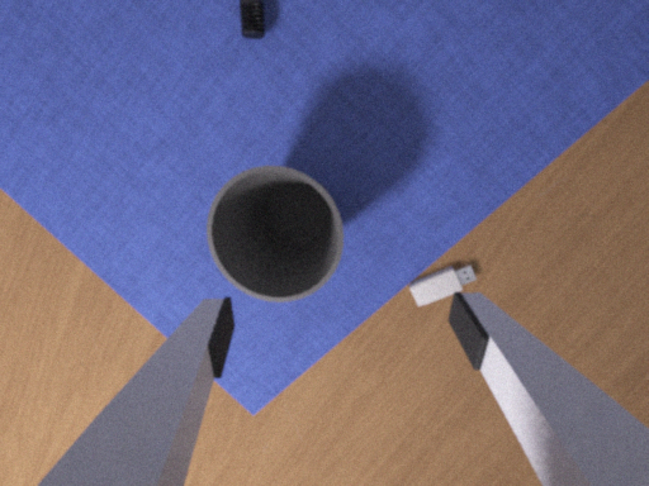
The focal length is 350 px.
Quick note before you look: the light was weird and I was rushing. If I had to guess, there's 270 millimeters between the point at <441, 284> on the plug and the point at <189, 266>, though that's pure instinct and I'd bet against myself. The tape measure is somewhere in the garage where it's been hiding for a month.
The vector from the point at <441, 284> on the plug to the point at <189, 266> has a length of 201 millimeters.
